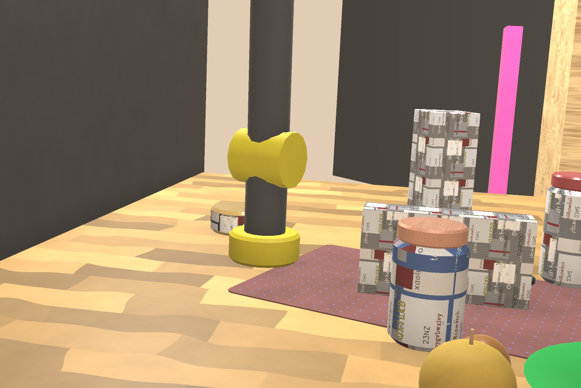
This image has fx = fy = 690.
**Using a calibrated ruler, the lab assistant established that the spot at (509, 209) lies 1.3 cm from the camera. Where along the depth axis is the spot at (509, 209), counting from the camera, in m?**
It looks closer to 1.256 m, so I'd double-check that 1.3 cm.

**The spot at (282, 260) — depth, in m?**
About 0.805 m

